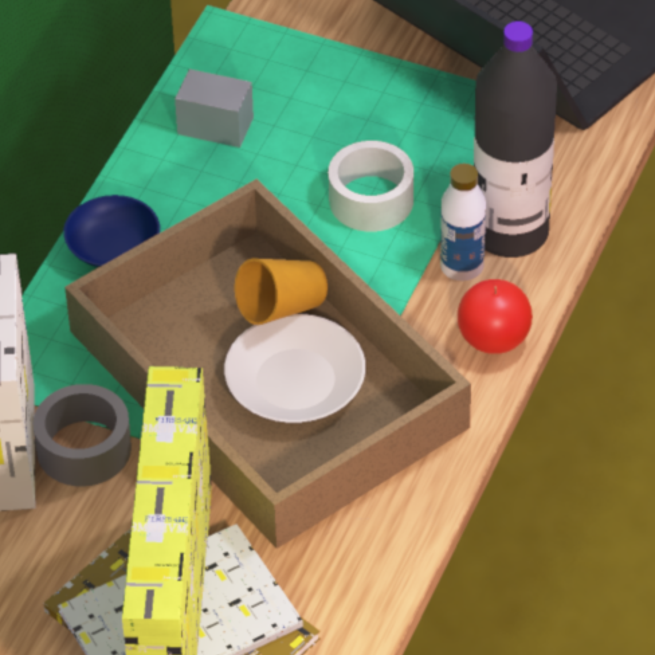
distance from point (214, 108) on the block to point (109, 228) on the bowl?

The distance from point (214, 108) on the block to point (109, 228) on the bowl is 0.19 m.

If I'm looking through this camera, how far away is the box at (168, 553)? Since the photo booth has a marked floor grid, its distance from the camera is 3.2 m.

The box at (168, 553) sits 3.2 m from the camera.

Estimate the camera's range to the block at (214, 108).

The camera is separated from the block at (214, 108) by 3.87 m.

